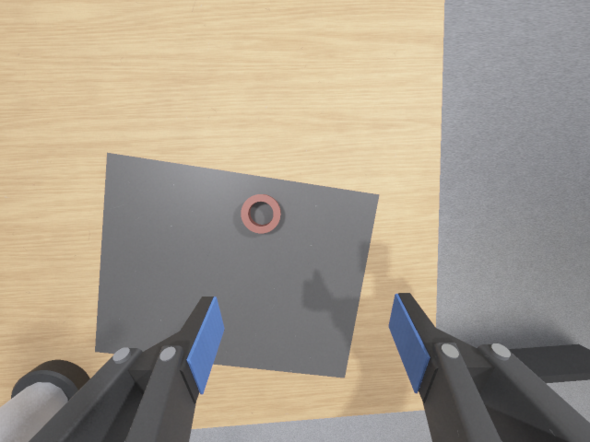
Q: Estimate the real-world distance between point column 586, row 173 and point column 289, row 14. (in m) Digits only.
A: 1.92
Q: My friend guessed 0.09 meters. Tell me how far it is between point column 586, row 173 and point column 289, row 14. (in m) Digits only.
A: 1.92
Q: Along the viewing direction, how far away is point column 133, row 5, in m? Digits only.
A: 0.29
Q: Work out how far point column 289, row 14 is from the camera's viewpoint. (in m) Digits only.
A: 0.29
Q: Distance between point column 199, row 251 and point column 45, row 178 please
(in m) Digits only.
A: 0.21
